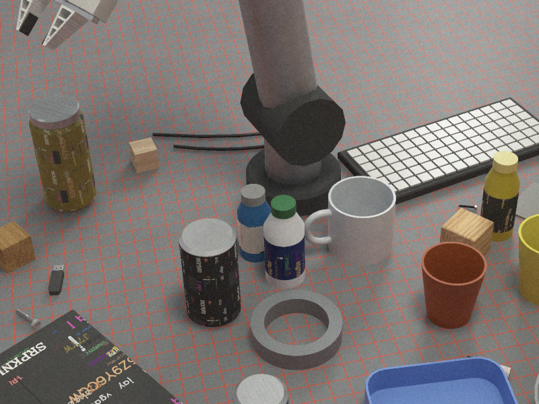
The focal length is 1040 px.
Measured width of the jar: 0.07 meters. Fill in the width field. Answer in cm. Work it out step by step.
Actual span = 7.0 cm (given)
So the width is 7.0 cm.
